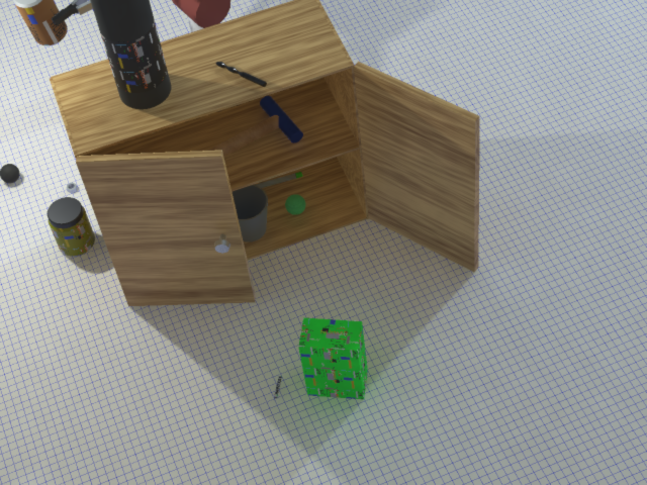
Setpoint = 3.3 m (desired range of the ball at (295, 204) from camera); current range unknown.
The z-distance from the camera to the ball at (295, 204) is 2.53 m.
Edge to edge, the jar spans 0.07 m.
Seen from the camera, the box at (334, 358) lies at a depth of 2.2 m.
